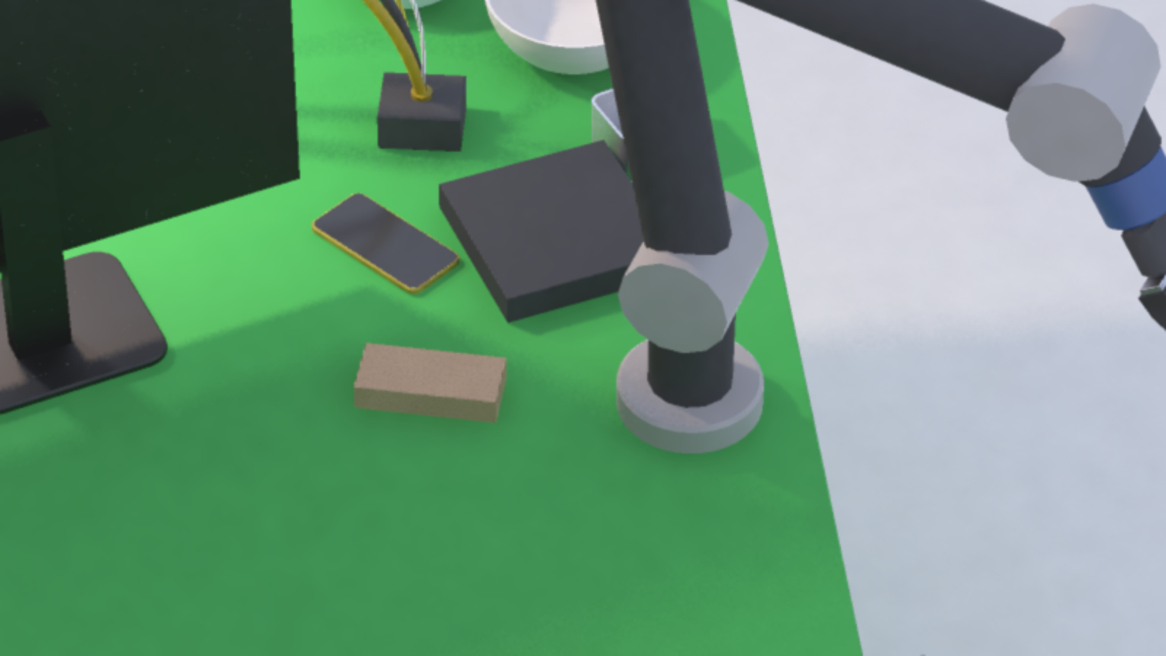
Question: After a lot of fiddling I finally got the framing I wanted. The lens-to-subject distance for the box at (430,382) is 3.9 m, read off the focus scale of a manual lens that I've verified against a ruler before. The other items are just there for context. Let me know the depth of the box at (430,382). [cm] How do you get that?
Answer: Depth ≈ 390.0 cm (given)
No estimate is needed, so the answer is 390.0 cm.
